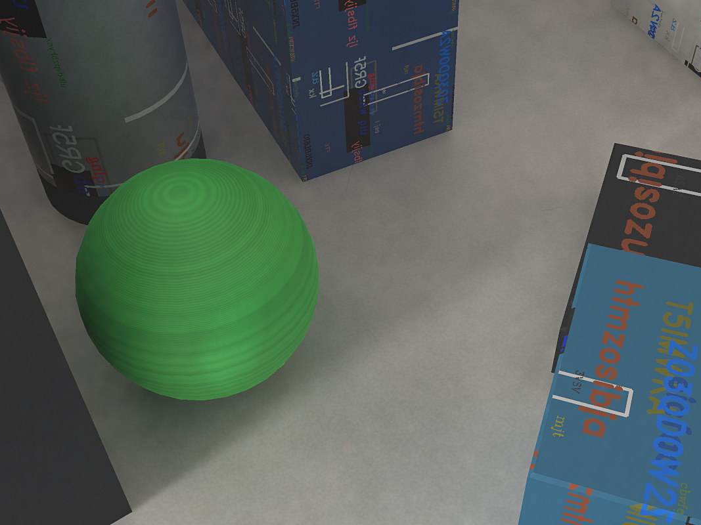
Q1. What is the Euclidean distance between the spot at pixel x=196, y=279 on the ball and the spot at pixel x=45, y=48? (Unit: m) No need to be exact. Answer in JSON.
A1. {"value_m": 0.09}

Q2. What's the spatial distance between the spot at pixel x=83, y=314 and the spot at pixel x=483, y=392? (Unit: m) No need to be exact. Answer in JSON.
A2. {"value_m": 0.11}

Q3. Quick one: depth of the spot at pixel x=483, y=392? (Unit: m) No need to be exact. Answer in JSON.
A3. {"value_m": 0.28}

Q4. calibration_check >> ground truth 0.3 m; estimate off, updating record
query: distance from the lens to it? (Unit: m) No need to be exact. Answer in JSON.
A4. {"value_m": 0.3}

